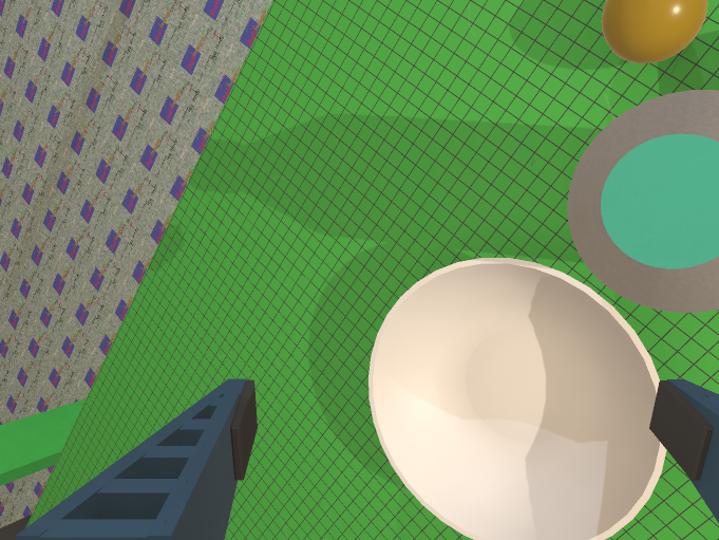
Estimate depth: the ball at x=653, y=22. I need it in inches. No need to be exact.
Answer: That's 10 inches.
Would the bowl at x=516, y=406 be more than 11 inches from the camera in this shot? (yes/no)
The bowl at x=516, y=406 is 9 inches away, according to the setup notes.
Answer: no
